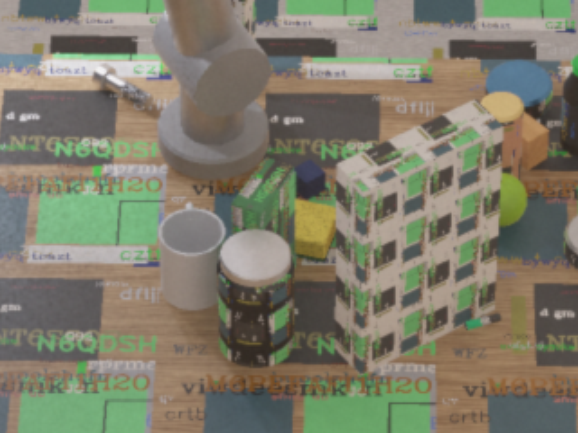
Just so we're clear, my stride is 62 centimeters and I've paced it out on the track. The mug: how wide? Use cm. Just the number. 7
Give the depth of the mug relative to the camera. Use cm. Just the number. 456
